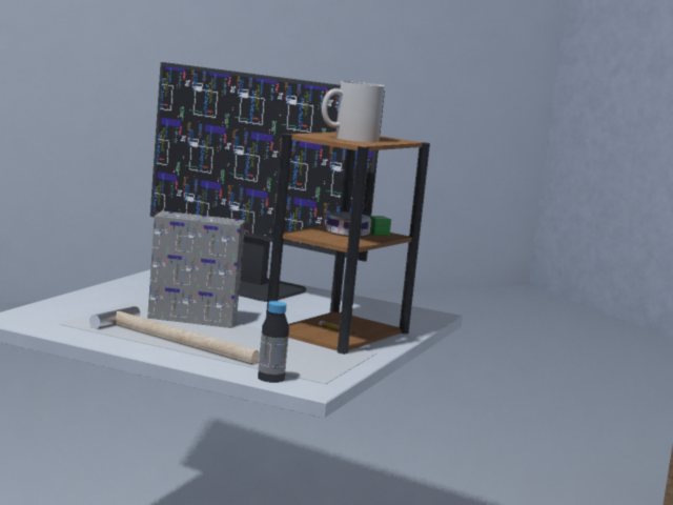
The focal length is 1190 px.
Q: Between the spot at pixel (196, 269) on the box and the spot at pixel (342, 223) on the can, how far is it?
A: about 0.29 m
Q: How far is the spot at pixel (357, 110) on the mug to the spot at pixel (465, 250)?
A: about 4.07 m
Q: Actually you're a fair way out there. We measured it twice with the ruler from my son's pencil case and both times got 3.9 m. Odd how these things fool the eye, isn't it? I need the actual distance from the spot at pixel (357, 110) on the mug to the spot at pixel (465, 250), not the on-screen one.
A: 3.9 m
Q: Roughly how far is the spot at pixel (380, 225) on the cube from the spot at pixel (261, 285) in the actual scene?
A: about 0.41 m
